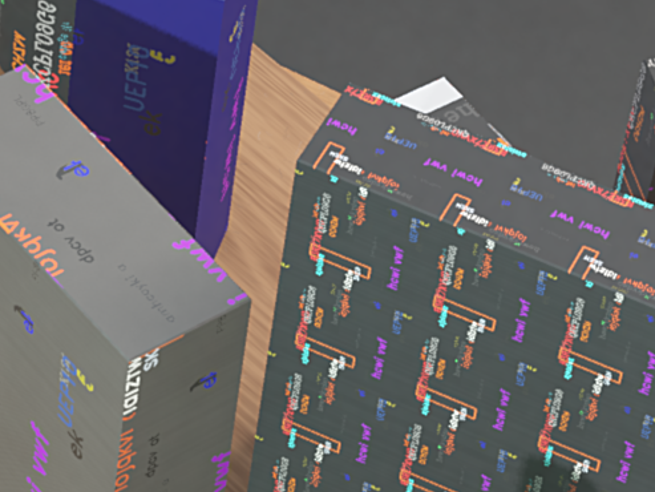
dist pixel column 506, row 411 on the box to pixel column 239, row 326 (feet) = 0.4
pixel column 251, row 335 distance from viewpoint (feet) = 6.1
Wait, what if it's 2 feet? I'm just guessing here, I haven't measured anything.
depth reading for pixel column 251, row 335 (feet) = 6.1
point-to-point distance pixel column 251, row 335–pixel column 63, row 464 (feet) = 0.8
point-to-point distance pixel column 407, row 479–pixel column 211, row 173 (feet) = 0.8
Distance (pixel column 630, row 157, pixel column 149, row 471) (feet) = 1
